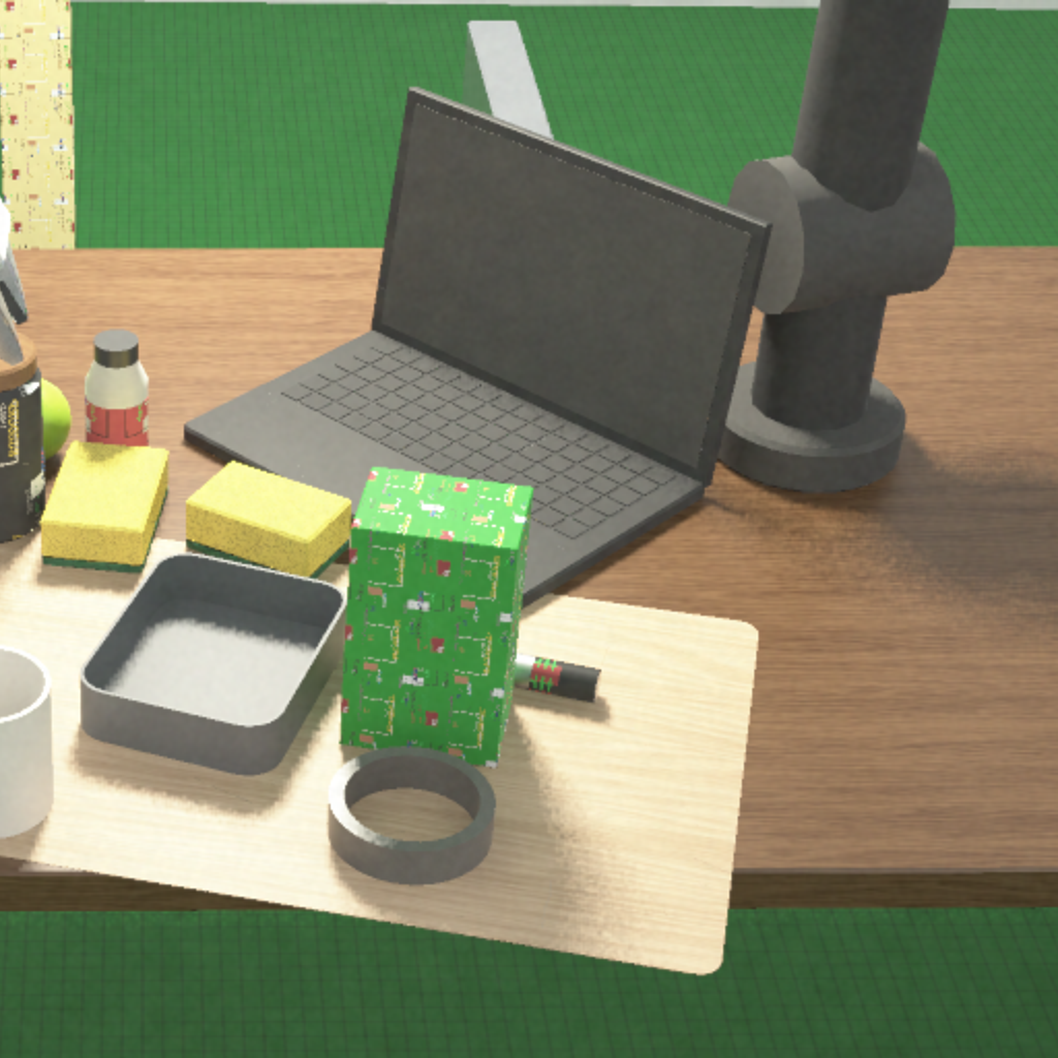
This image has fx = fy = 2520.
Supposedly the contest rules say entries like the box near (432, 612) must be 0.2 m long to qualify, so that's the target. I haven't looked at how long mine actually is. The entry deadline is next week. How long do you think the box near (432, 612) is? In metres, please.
0.16 m
